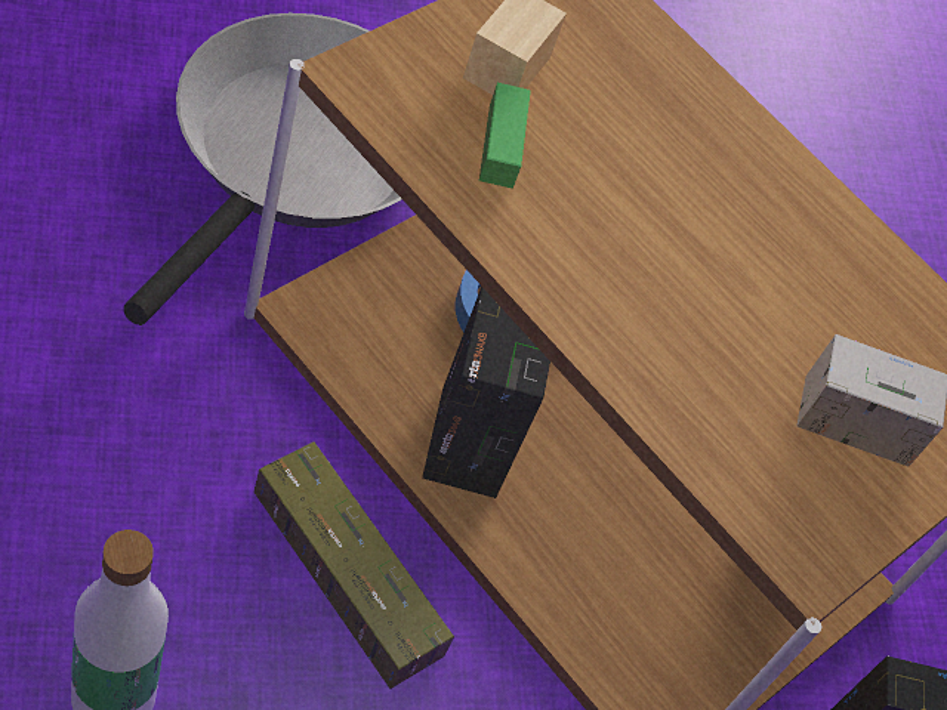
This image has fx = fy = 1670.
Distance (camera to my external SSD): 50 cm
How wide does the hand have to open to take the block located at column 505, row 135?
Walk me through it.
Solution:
Distance from the camera ≈ 112.7 cm
Opposite edges: (485, 132), (523, 138)
Size in pixels = √((523 − 485)² + (138 − 132)²) = 38 px
Physical size = distance from the camera × size in pixels / focal length = 112.7 × 38 / 1670 = 2.6 cm
